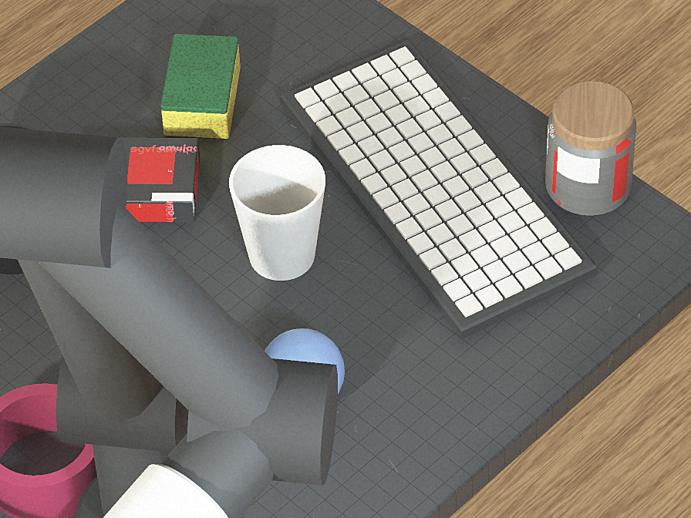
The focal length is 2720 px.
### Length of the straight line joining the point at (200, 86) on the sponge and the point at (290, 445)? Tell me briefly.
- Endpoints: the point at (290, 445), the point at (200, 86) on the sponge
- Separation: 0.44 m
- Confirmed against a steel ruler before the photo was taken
0.44 m

